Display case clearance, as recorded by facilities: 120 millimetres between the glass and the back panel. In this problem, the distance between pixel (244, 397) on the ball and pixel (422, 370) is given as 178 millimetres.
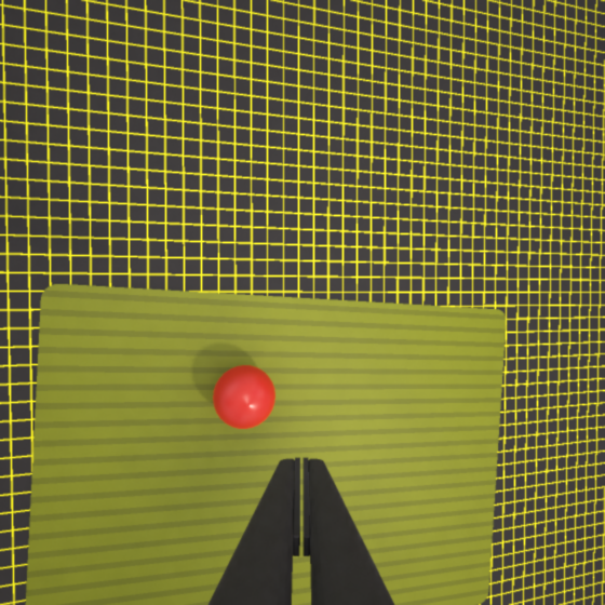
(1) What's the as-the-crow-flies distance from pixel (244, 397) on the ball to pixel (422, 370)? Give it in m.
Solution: 0.178 m
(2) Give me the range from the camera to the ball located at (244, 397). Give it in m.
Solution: around 0.266 m
